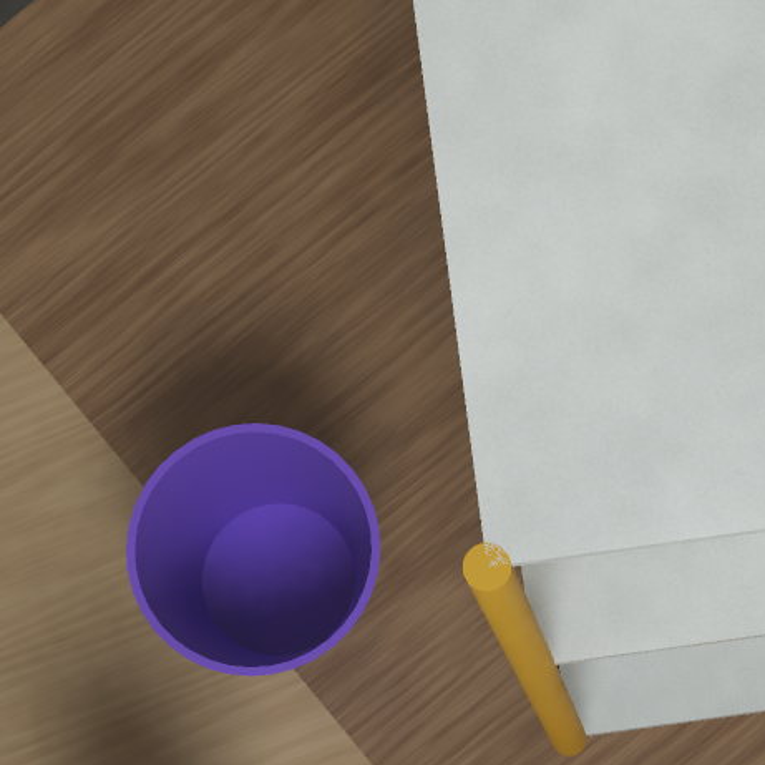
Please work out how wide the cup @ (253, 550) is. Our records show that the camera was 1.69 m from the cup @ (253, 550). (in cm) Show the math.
Depth = 169.0 cm, as given
Endpoints: (126, 549), (379, 549)
Span in pixels = 379 - 126 = 253 px
Focal length ~ 4940 px
Real span = depth * span in pixels / focal length = 169.0 * 253 / 4940 = 8.7 cm
